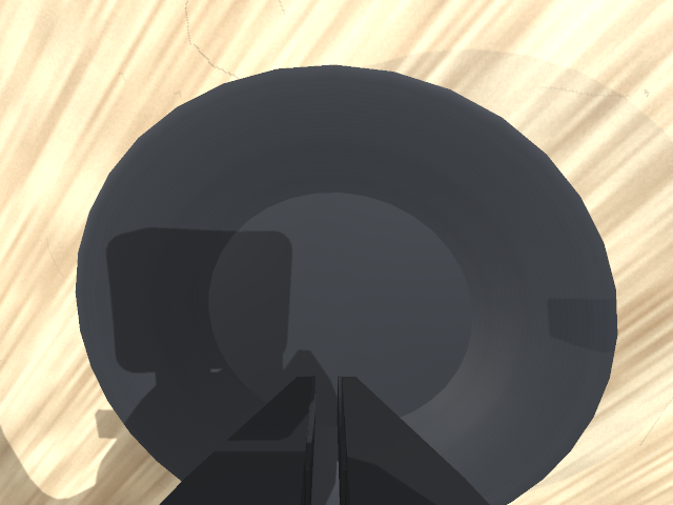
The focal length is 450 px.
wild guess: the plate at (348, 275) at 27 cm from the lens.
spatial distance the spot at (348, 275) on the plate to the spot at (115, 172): 7 cm
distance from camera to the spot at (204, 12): 12 cm
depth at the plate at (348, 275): 13 cm
